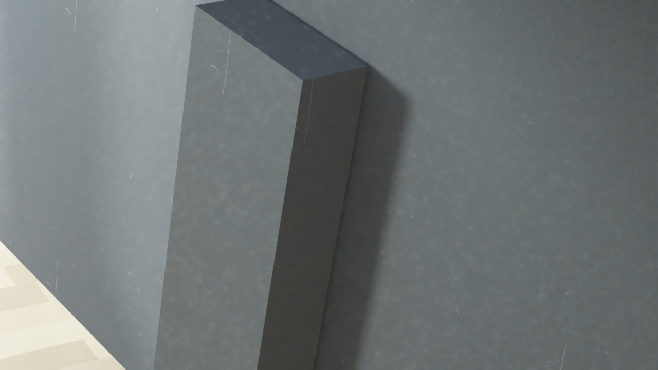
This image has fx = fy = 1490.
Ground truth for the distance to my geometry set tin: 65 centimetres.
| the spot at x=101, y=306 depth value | 61 centimetres |
